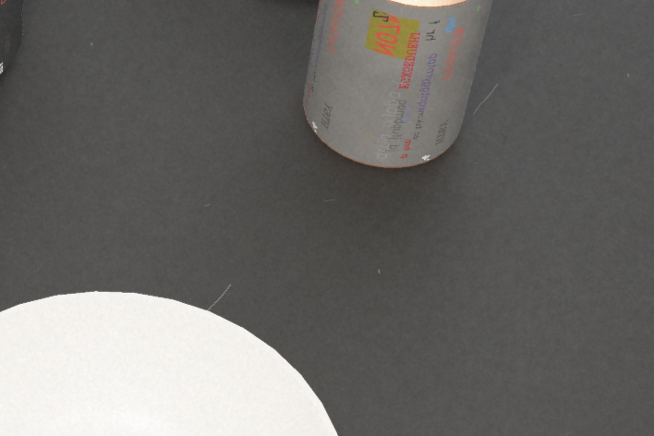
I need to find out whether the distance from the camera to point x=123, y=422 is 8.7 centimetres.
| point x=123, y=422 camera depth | 91.9 centimetres |
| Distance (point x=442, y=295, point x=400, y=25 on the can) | 12 centimetres |
